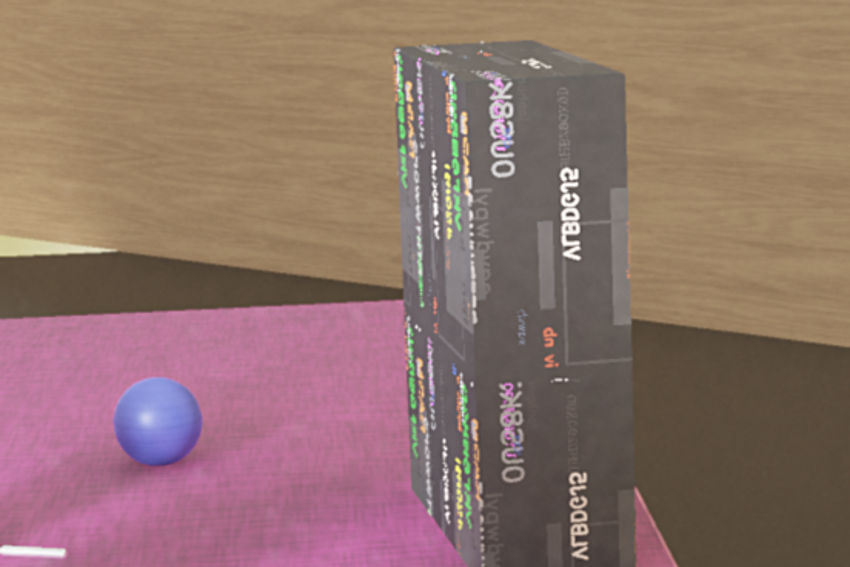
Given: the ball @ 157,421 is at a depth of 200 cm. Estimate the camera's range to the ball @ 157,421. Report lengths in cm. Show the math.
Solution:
Distance from the camera ~ 200.0 cm (as stated)
So the depth is 200.0 cm.
